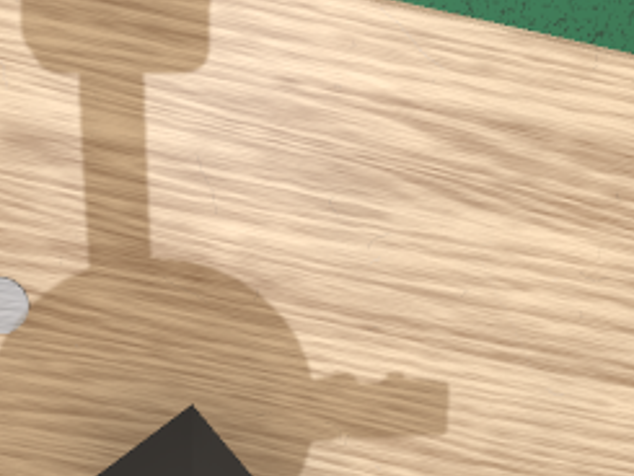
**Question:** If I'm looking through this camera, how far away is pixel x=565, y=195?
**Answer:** around 27.3 cm

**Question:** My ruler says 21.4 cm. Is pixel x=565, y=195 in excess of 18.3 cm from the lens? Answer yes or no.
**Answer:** yes

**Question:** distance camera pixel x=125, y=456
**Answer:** around 21 cm

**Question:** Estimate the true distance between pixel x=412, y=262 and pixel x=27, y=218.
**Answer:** around 9.7 cm

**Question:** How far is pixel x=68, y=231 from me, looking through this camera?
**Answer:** around 19.7 cm

